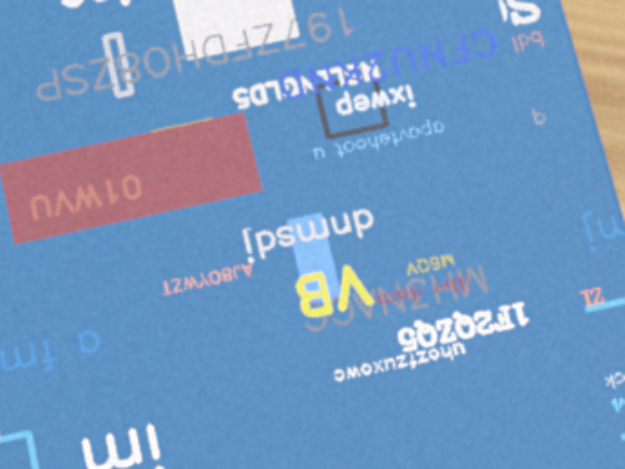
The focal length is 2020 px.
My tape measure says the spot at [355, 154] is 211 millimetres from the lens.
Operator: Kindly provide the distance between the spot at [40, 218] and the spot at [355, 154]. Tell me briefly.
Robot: It comes to 33 millimetres.
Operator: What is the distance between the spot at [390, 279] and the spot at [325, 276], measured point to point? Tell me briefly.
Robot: Straight line: 7 millimetres.
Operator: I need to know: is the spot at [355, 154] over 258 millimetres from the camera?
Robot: no
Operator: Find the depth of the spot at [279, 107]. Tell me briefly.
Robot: The camera is 212 millimetres from the spot at [279, 107].
